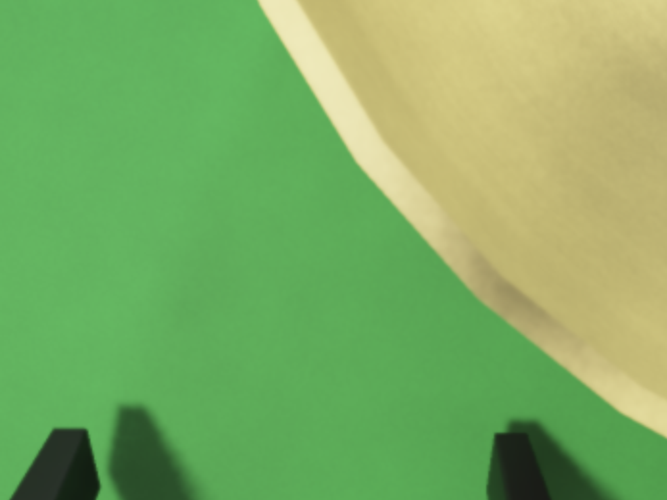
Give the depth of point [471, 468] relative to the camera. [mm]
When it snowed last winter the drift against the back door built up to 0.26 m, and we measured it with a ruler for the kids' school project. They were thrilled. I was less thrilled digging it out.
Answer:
Approximately 128 mm
